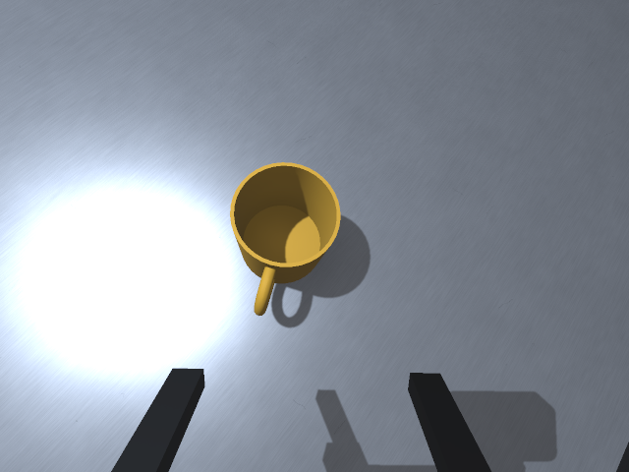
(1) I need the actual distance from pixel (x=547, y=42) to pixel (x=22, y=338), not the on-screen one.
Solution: 725 mm
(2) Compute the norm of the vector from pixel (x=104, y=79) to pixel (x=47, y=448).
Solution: 370 mm or so.
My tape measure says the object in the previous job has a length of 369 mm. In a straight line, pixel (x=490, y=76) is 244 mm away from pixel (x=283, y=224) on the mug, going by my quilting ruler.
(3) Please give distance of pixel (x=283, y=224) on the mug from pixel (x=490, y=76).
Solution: Straight line: 244 mm.
